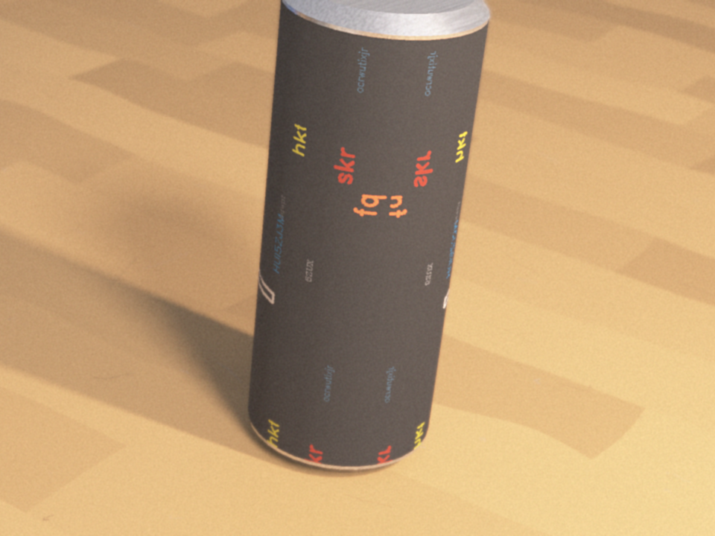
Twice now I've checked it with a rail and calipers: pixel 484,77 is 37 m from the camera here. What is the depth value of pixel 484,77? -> About 0.713 m, going by the photo. Is 37 m a typo?
